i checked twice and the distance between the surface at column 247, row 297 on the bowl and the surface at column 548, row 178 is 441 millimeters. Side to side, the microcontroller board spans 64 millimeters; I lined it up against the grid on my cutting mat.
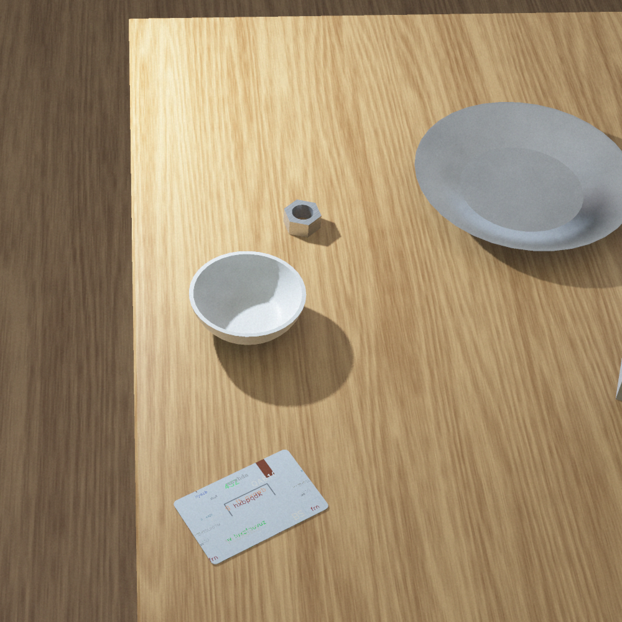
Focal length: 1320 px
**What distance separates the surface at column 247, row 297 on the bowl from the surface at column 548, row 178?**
You said it's 441 millimeters.

